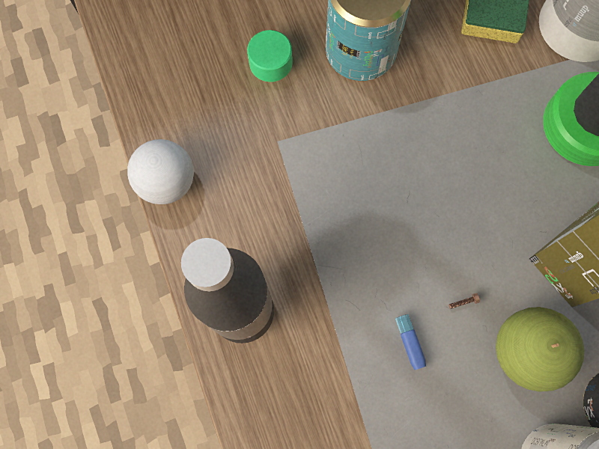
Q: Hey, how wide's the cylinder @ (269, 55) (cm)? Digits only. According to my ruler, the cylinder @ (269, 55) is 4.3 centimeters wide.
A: 4.3
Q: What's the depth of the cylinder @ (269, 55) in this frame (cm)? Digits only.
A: 64.9
